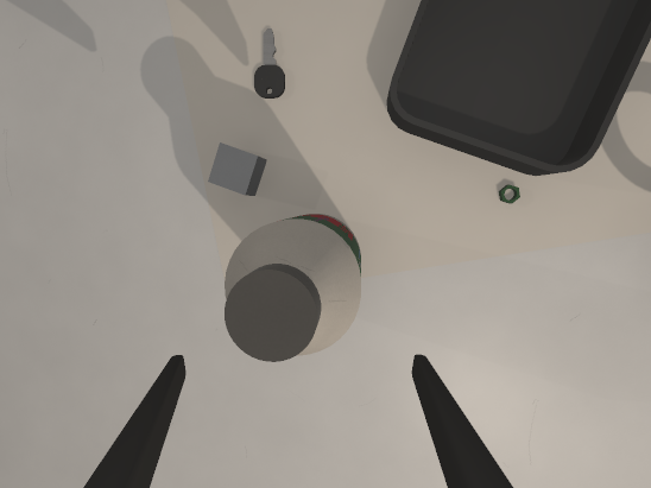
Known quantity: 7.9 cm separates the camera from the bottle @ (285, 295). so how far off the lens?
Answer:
That's 7.9 cm.
